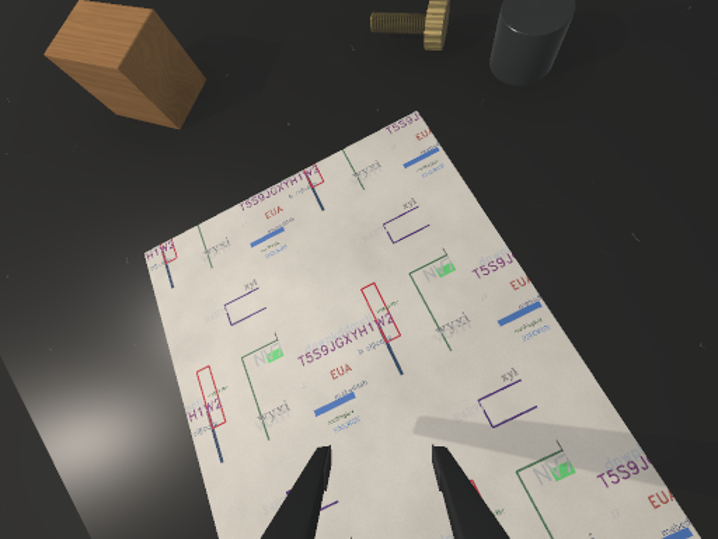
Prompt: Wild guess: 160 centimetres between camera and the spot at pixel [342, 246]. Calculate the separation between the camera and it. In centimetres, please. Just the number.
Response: 21.5

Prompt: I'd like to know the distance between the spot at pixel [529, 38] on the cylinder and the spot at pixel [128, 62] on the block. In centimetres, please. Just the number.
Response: 23.8

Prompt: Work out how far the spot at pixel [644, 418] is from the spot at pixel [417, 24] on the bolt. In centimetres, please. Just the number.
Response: 26

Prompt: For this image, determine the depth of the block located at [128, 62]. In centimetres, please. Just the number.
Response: 21.5

